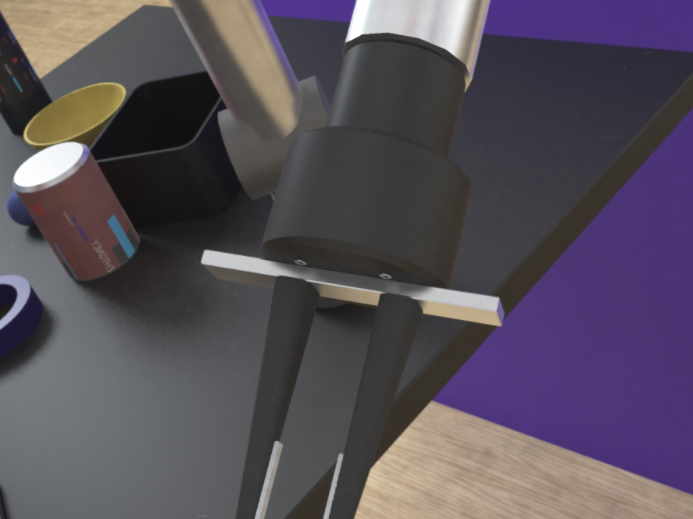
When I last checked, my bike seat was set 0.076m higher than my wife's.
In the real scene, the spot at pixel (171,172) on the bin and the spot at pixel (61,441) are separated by 0.285m, point to point.
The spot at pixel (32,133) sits 1.358m from the camera.
